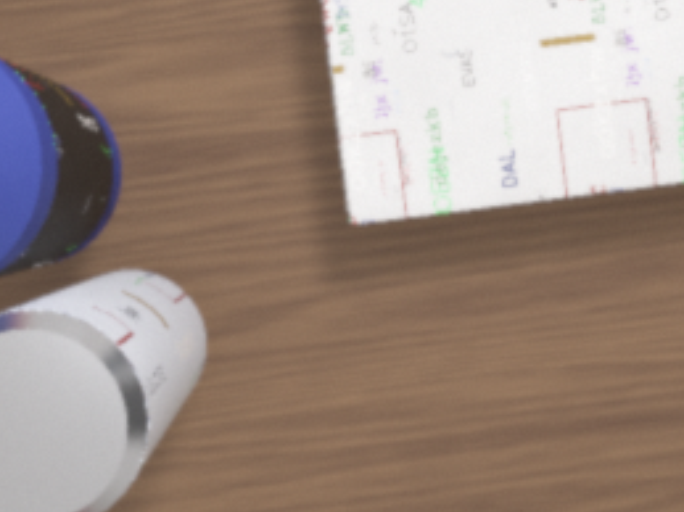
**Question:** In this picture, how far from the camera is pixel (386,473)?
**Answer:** Its depth is about 373 millimeters.

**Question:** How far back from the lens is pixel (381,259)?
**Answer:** I'd estimate 368 millimeters.

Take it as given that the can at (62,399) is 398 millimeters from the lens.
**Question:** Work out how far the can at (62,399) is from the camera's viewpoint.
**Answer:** Depth: 398 millimeters.

